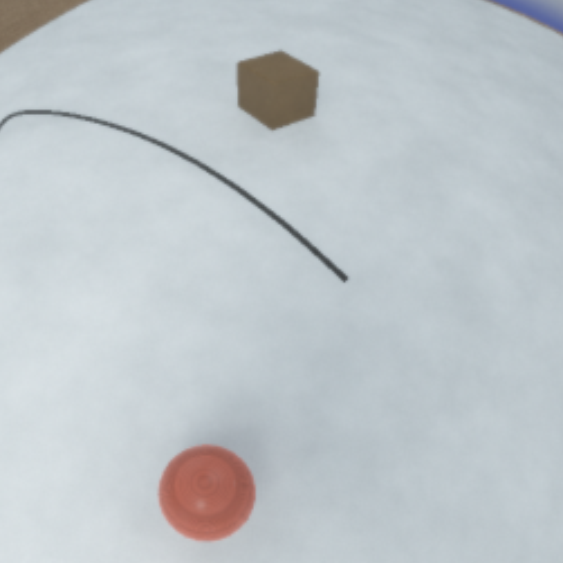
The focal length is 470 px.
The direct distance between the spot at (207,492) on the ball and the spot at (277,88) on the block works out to 275 millimeters.
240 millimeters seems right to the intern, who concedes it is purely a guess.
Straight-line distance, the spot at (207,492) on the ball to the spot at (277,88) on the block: 275 millimeters.
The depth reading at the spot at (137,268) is 261 millimeters.
